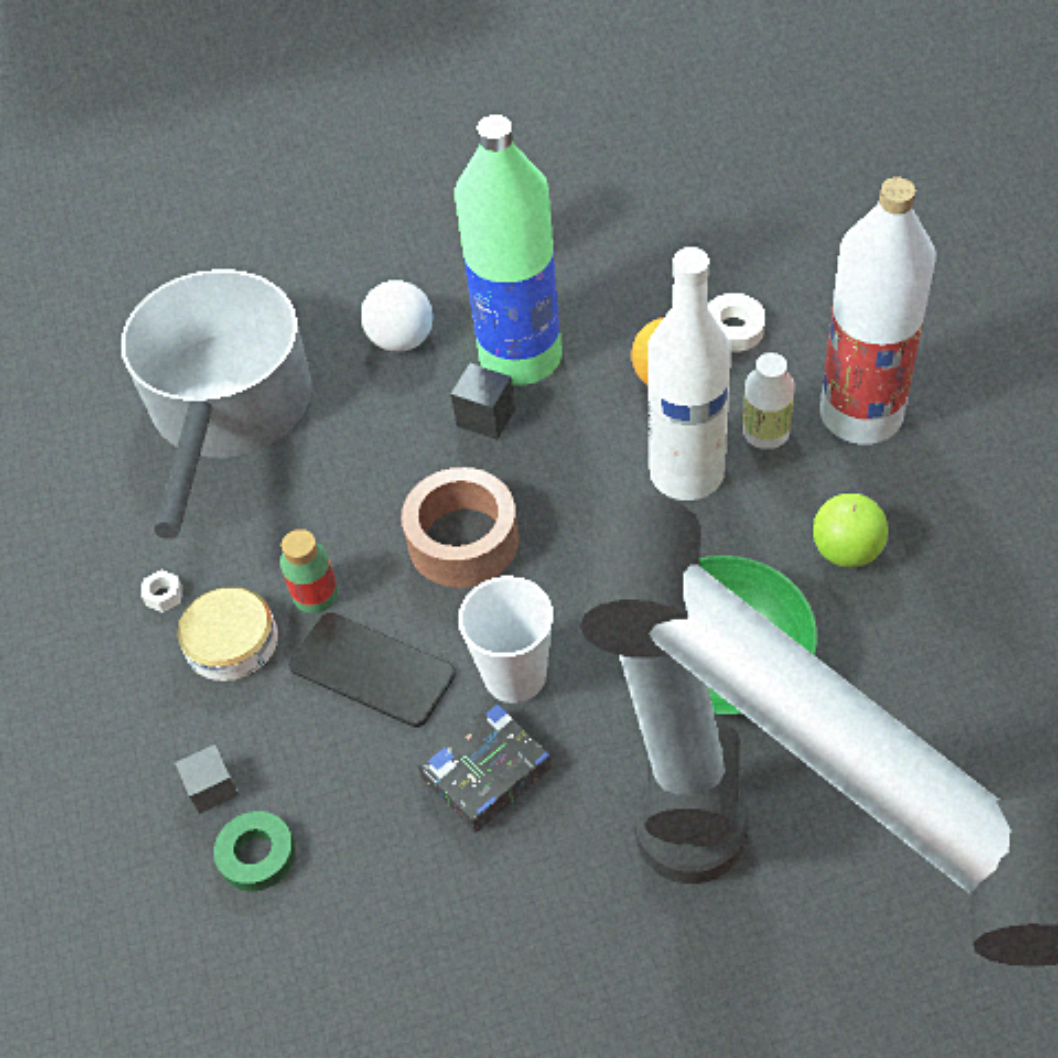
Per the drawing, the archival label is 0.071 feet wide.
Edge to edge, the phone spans 0.2 feet.
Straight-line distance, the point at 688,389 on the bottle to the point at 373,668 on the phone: 1.3 feet.
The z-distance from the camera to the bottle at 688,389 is 4.7 feet.
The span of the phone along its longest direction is 0.5 feet.
